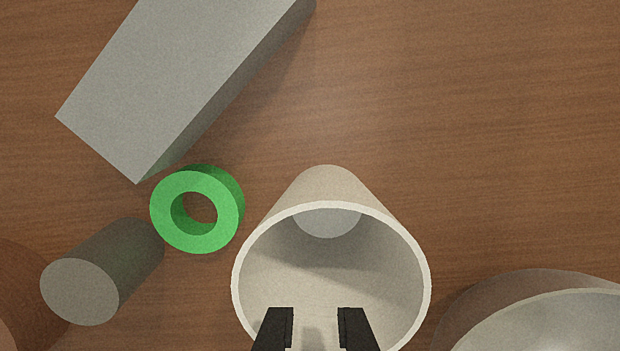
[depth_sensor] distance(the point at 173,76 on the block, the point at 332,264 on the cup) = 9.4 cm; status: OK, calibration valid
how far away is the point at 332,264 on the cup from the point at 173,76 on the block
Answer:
9.4 cm
